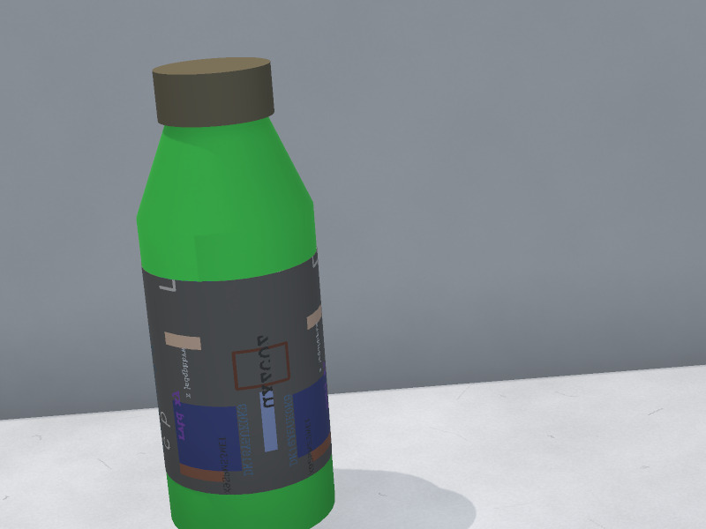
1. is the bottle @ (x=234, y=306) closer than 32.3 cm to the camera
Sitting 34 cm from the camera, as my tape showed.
no
